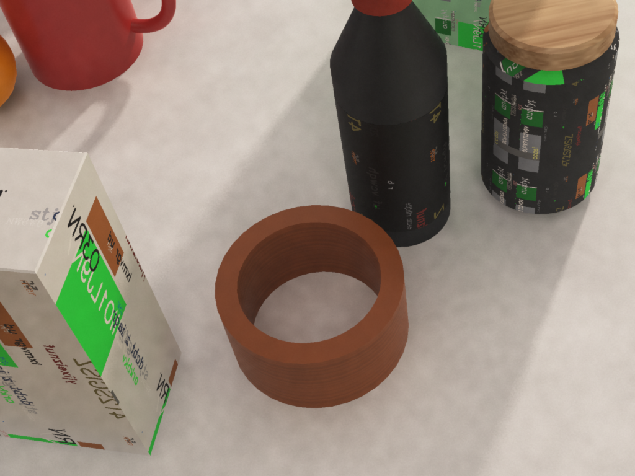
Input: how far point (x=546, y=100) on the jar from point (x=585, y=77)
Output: About 2 centimetres
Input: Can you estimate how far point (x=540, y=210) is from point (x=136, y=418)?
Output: About 26 centimetres
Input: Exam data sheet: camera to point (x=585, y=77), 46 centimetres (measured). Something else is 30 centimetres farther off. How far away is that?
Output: 76 centimetres
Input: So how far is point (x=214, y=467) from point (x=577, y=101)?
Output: About 25 centimetres
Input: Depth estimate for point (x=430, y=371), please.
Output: About 50 centimetres
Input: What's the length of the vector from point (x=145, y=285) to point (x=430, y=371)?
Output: About 15 centimetres
